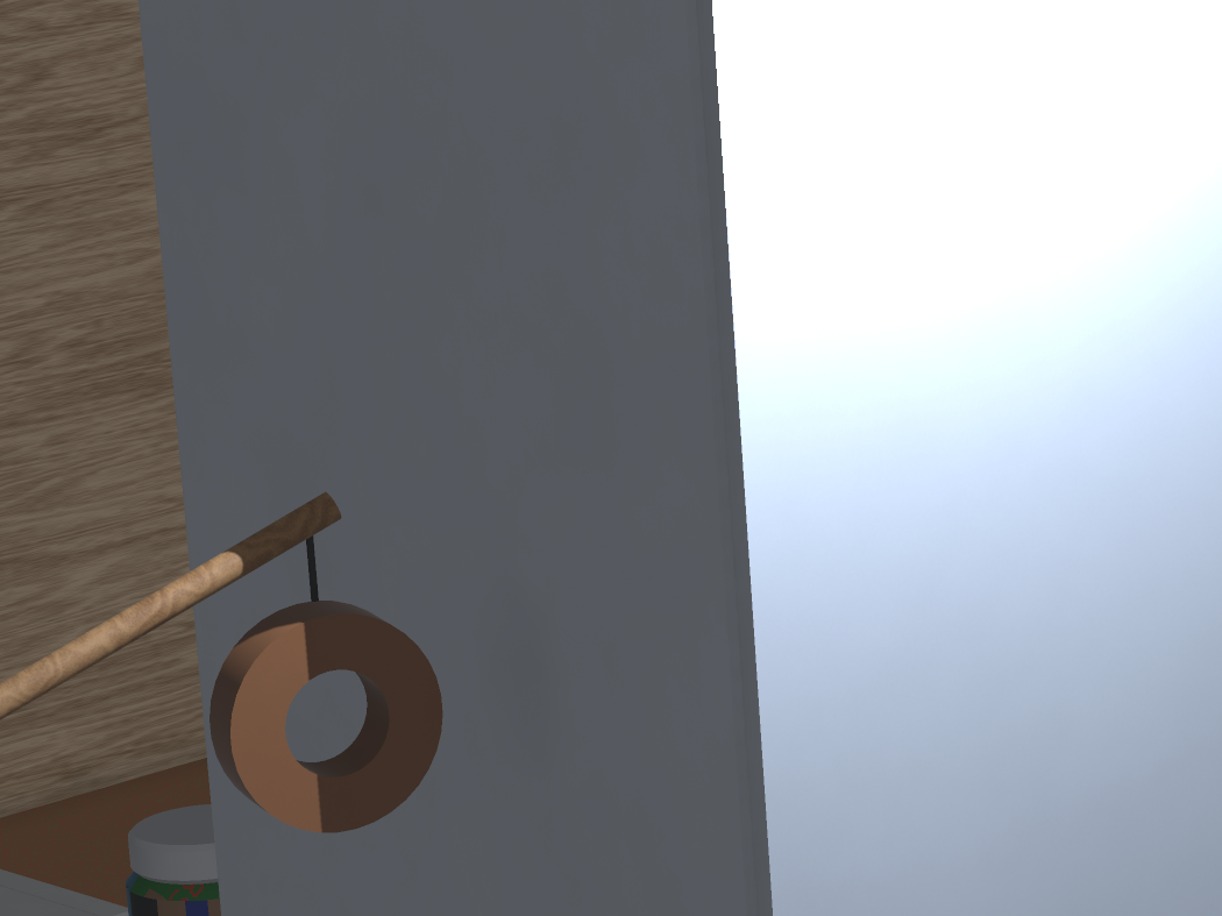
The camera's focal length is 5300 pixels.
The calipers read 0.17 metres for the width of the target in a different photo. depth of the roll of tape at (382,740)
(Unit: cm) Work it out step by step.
Actual size ≈ 6.8 cm
Opposite edges: (228, 655), (423, 777)
Size in pixels = √((423 − 228)² + (777 − 655)²) = 230 px
Depth = focal length × actual size ÷ size in pixels = 5300 × 6.8 ÷ 230 = 156.7 cm
